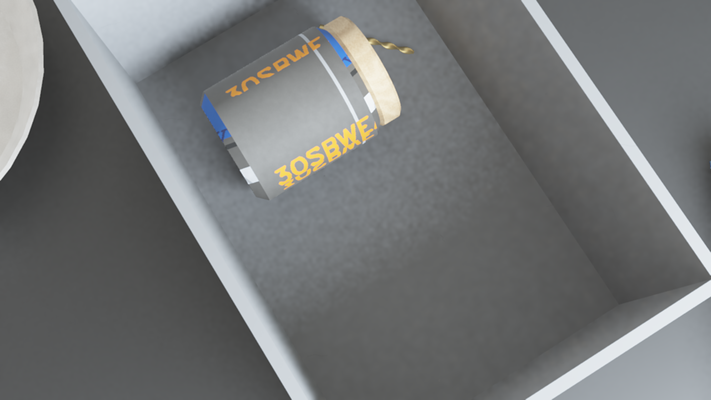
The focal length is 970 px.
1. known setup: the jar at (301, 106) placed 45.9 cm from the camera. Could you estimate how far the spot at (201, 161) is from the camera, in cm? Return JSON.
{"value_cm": 51.9}
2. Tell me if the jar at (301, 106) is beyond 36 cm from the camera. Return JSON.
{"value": true}
